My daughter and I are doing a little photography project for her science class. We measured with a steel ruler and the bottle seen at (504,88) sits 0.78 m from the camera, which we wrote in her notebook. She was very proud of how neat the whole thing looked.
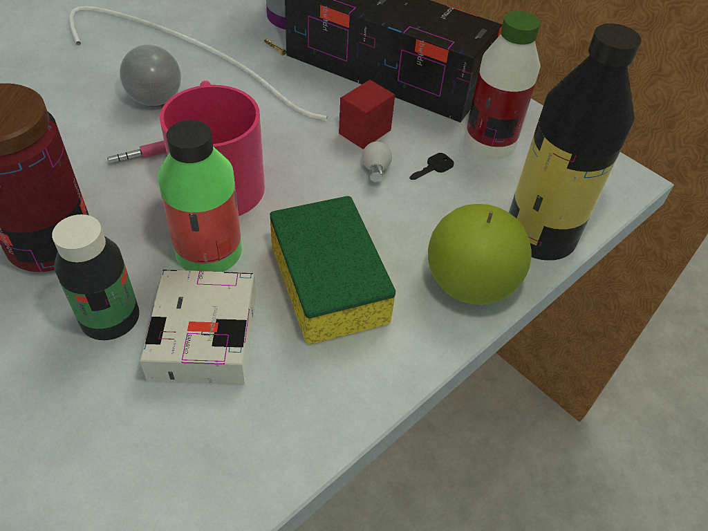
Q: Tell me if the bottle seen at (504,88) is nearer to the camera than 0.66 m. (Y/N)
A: N
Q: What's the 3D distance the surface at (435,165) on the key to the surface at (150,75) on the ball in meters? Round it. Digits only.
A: 0.37
